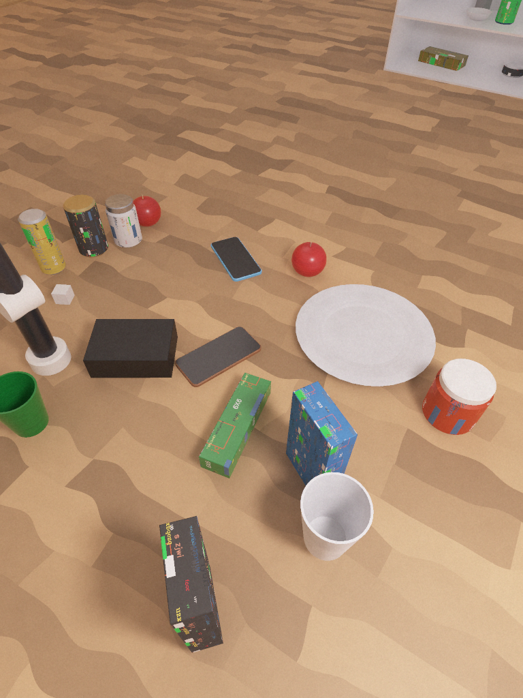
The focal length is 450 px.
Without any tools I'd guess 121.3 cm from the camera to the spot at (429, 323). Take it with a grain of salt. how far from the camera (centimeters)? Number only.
87.4
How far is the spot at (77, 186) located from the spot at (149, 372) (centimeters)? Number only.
71.7
